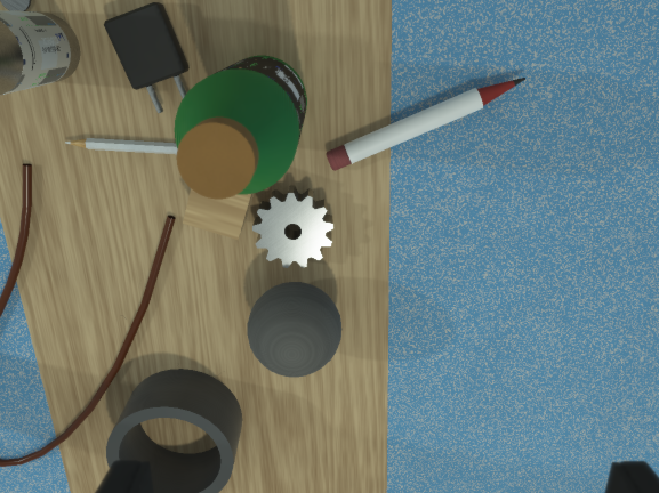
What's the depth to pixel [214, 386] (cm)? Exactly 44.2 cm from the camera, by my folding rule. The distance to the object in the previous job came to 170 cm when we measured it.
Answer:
44.2 centimetres
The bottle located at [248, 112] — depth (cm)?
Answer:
Approximately 23.5 centimetres
